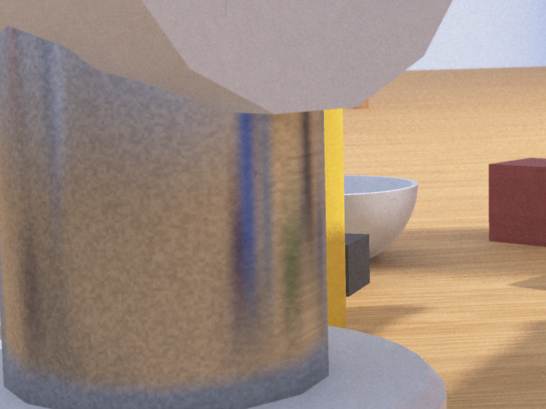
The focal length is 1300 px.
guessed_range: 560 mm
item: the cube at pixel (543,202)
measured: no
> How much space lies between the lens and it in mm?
717 mm.
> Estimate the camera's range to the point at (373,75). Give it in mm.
282 mm.
